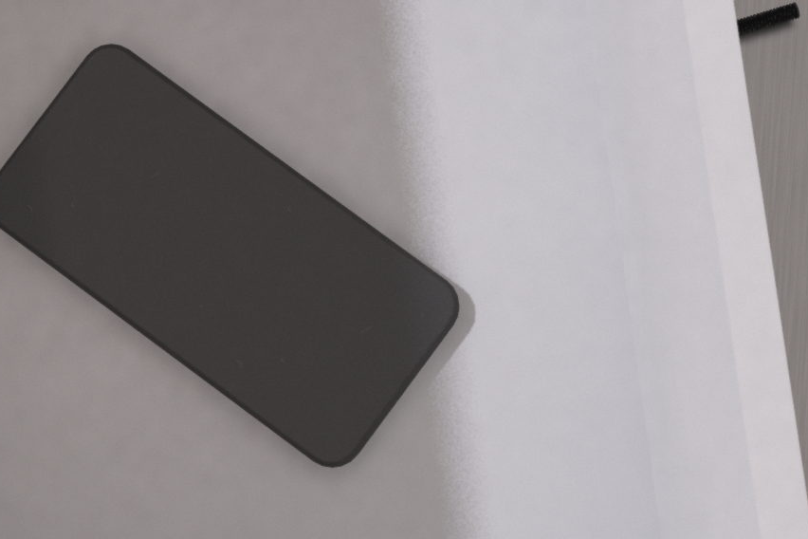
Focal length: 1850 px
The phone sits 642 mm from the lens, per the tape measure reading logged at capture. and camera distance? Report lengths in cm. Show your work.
Depth ≈ 64.2 cm, as given
Answer: 64.2 cm
